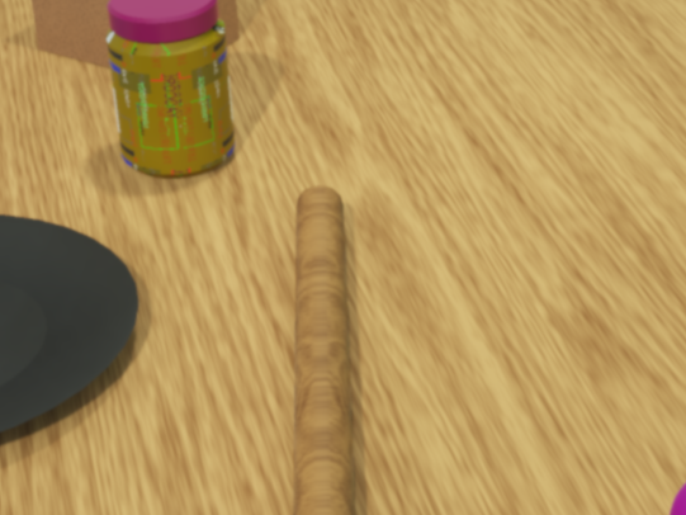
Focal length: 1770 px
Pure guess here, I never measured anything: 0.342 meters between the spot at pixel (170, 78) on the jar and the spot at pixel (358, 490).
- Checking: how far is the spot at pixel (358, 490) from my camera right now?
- 0.747 meters
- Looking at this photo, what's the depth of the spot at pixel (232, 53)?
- 1.139 meters
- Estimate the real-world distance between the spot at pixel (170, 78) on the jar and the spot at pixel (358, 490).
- 0.304 meters
